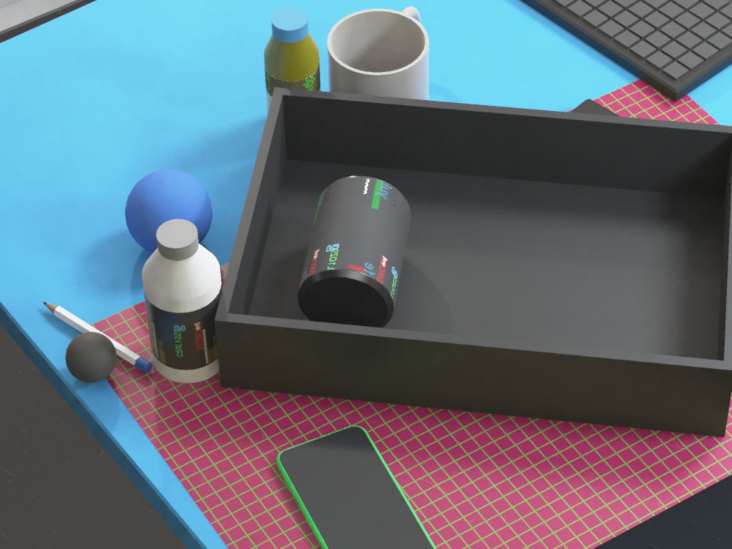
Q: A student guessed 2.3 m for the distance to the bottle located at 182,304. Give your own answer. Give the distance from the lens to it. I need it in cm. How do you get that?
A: Actual size ≈ 5.5 cm
Edges: (146, 304), (220, 297)
Size in pixels = √((220 − 146)² + (304 − 297)²) = 74 px
Focal length ≈ 2220 px
Depth = focal length × actual size ÷ size in pixels = 2220 × 5.5 ÷ 74 = 165.0 cm
